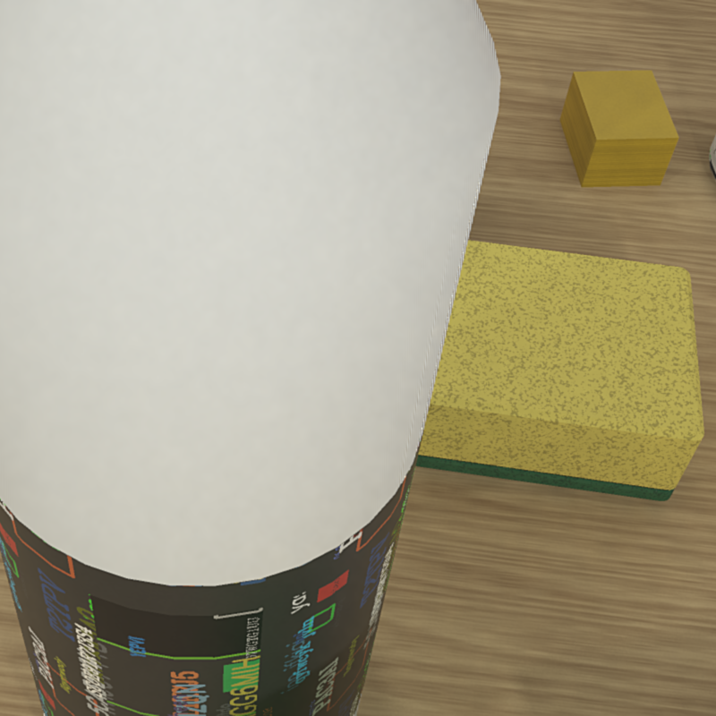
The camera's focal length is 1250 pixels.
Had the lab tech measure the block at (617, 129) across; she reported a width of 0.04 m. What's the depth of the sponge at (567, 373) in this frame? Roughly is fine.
approx. 0.35 m
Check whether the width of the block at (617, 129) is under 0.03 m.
no
